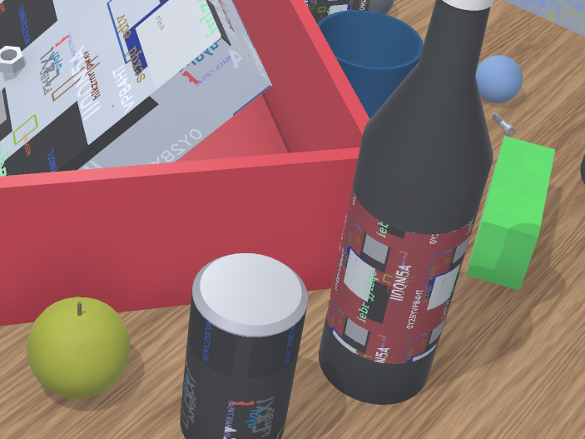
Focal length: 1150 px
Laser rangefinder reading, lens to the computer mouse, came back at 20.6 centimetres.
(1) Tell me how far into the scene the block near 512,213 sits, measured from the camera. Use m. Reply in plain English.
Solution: Along the camera's viewing axis, the block near 512,213 is 0.84 m out.
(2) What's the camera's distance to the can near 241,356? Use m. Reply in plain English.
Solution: Measured from the camera, the can near 241,356 is 0.638 m away.
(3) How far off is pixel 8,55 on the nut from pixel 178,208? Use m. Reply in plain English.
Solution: Between pixel 8,55 on the nut and pixel 178,208, the distance is 0.227 m.
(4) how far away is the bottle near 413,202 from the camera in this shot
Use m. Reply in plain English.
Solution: Seen from the camera, the bottle near 413,202 lies at a depth of 0.646 m.
